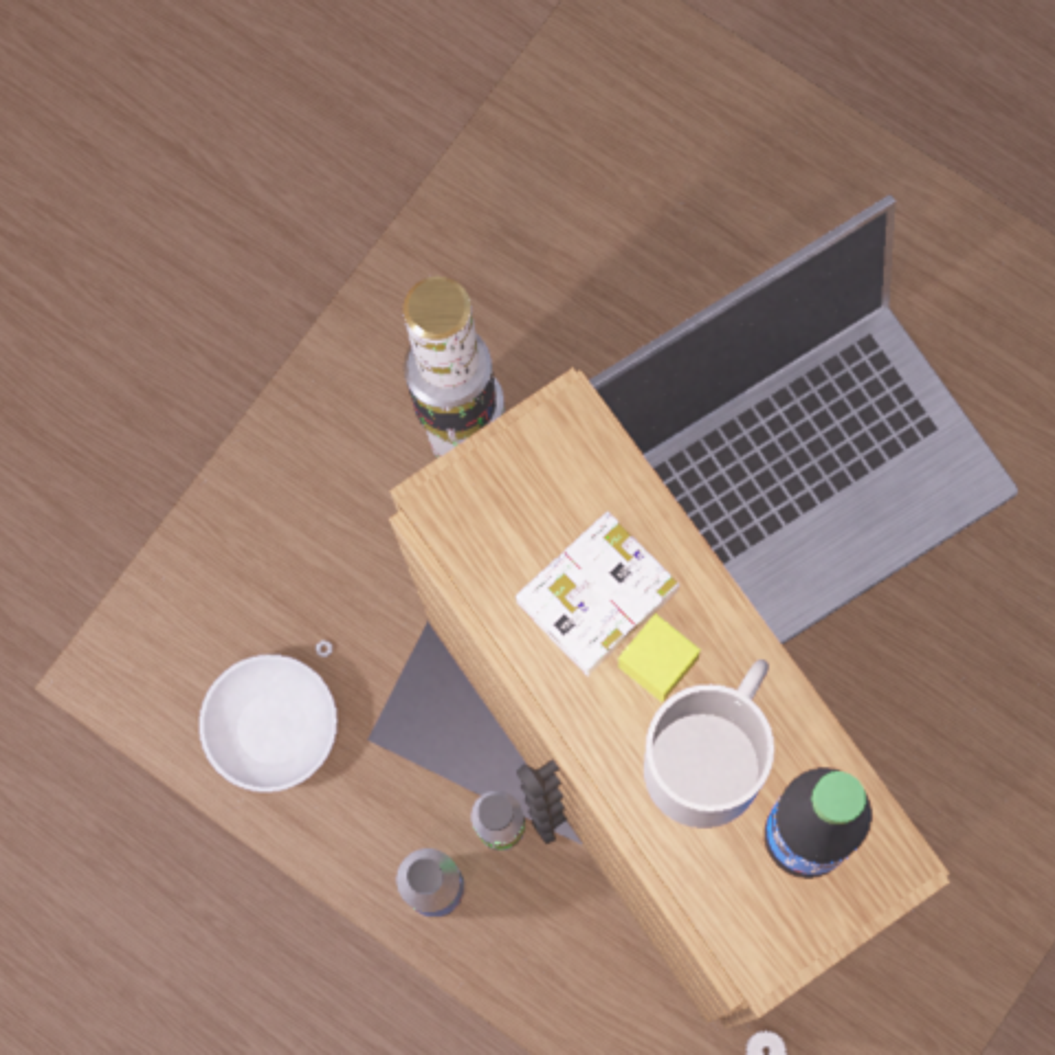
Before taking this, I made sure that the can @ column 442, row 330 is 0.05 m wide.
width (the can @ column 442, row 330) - 0.05 m
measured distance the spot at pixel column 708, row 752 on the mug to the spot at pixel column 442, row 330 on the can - 0.4 m
